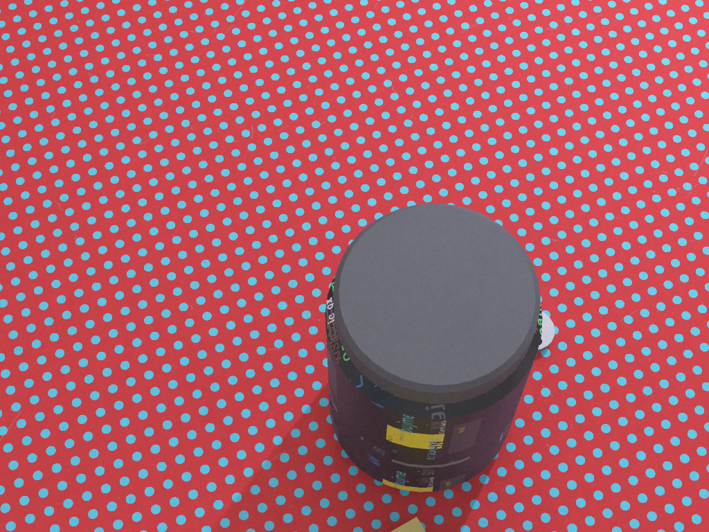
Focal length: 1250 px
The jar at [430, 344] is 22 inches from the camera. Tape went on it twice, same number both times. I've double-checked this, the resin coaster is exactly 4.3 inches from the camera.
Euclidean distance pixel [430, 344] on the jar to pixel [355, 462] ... 6 inches.
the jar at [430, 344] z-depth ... 22 inches.
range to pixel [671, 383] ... 28.4 inches.
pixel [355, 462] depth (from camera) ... 27.1 inches.
